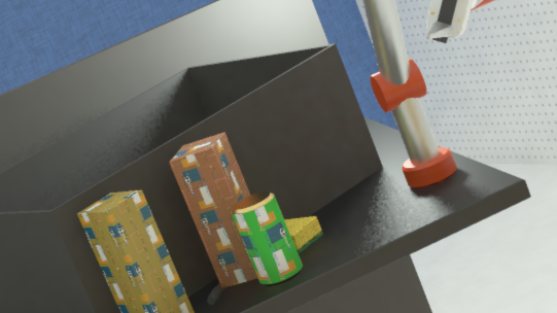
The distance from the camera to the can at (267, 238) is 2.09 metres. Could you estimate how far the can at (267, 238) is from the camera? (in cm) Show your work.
Distance from the camera: about 209.0 cm (from the question)
So the depth is 209.0 cm.
